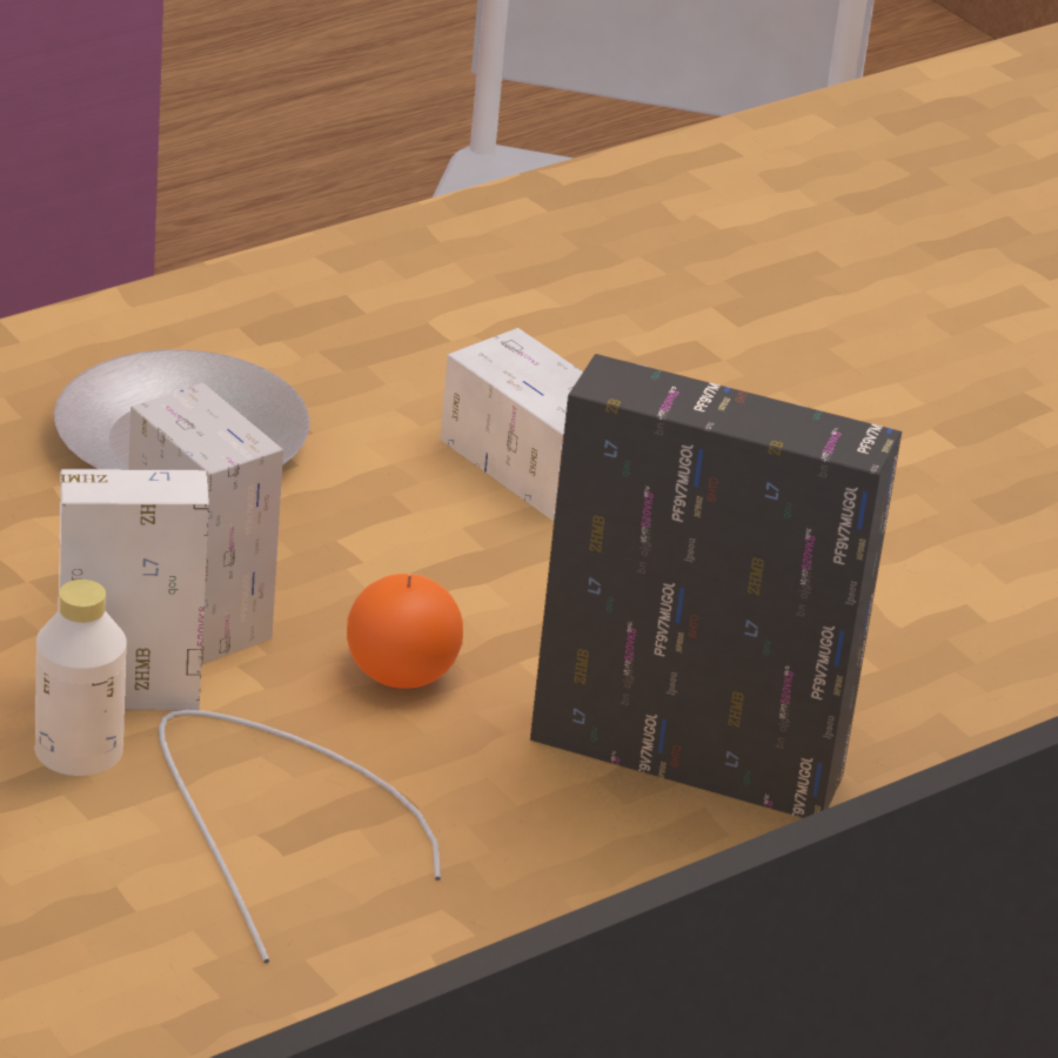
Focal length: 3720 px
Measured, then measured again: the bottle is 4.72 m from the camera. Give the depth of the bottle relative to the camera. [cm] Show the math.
Distance ≈ 472.0 cm (as stated)
There's nothing to calculate: the depth is 472.0 cm.
